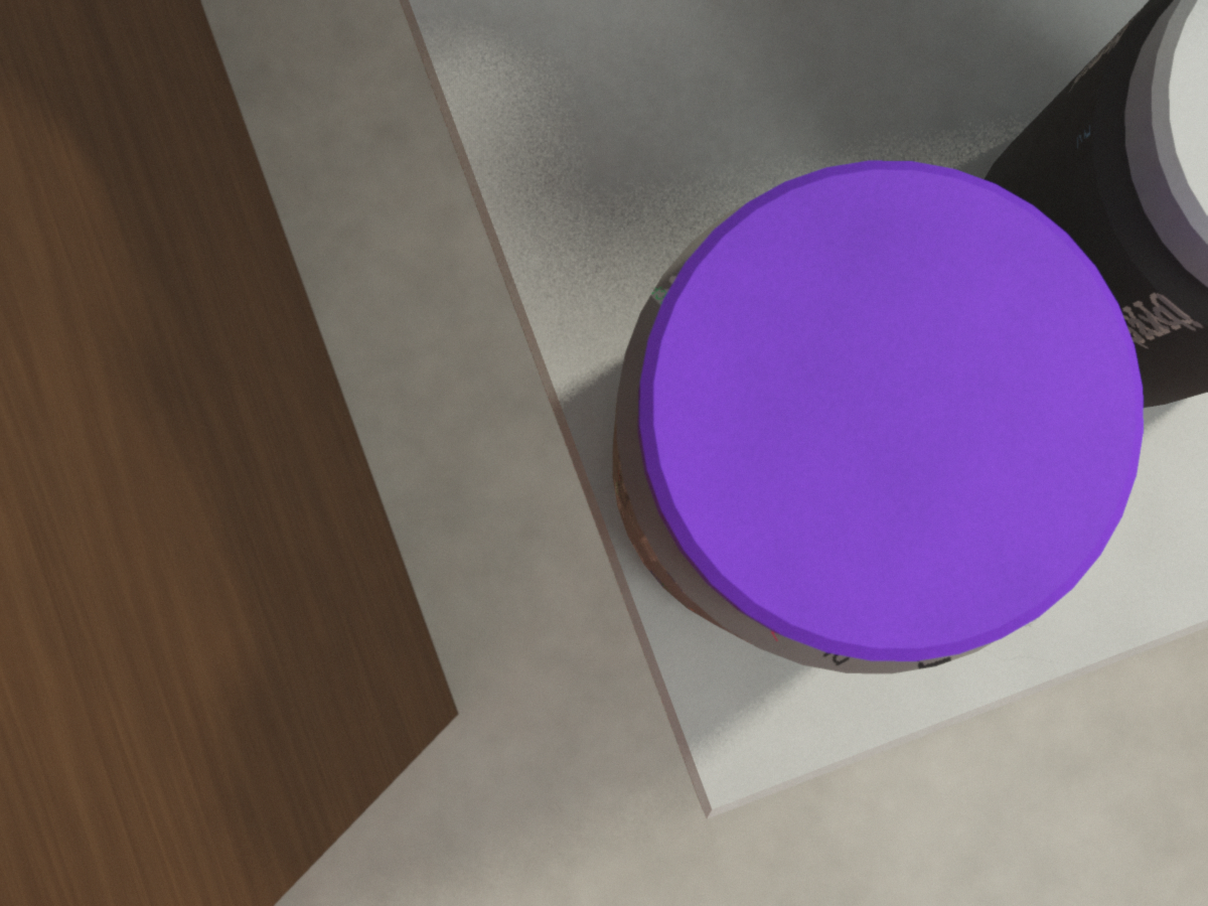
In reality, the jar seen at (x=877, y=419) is 8 centimetres wide.
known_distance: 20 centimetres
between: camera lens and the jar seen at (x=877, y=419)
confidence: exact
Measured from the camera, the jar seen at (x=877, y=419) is 20 centimetres away.
